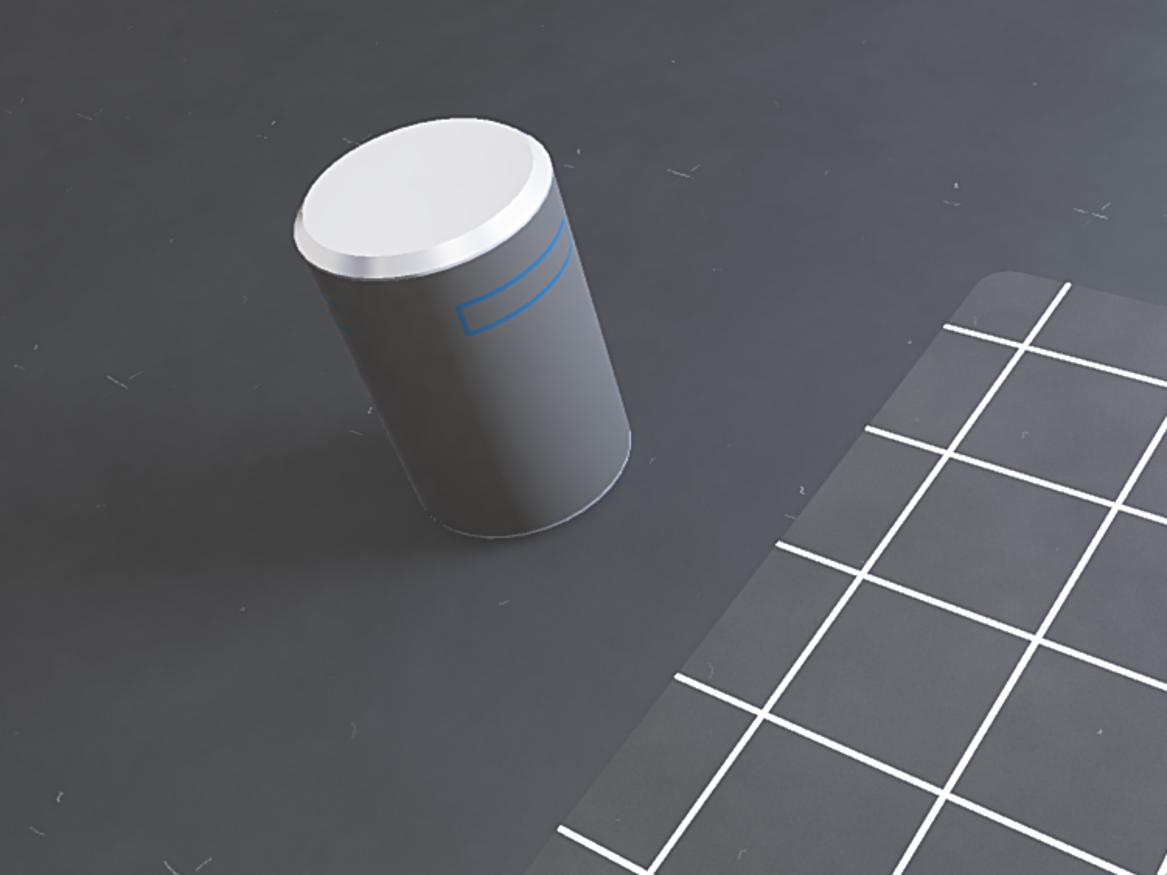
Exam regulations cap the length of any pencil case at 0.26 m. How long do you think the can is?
Around 0.125 m
